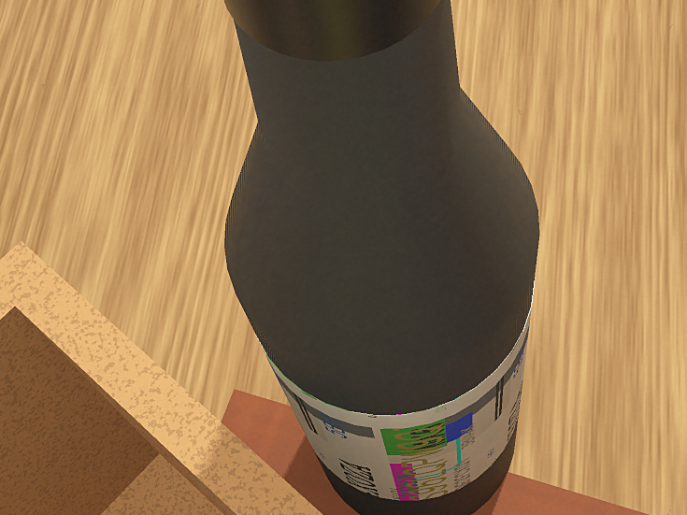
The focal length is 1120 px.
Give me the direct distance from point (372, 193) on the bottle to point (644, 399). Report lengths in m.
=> 0.195 meters.
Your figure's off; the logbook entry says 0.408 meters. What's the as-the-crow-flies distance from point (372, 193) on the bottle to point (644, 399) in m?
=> 0.408 meters.
